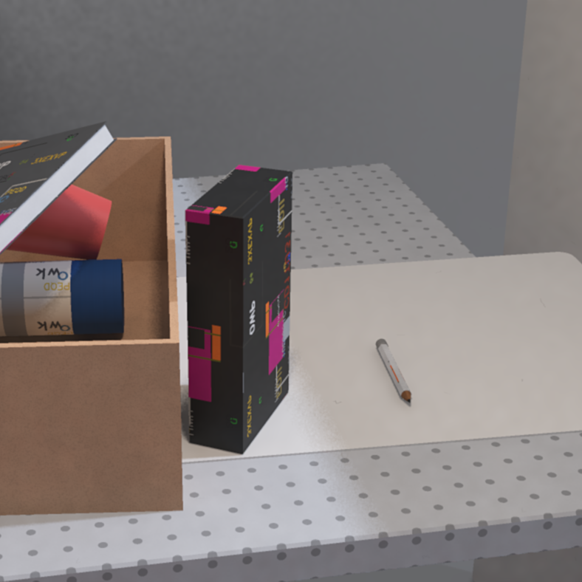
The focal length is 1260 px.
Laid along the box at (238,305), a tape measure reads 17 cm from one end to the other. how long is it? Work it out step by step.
Real size ≈ 17.0 cm, as given
Answer: 17.0 cm
